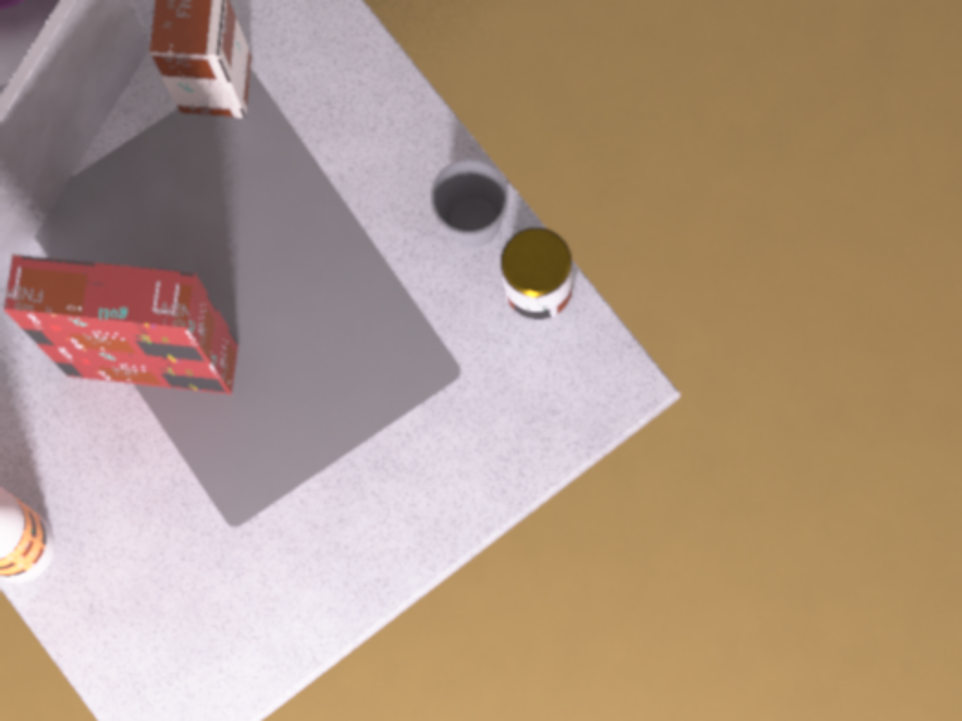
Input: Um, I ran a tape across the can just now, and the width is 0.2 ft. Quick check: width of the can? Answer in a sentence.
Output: The true width of the can is 0.2 ft.
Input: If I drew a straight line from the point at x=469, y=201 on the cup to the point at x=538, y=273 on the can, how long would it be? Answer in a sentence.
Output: A string stretched from the point at x=469, y=201 on the cup to the point at x=538, y=273 on the can would measure 0.5 ft.
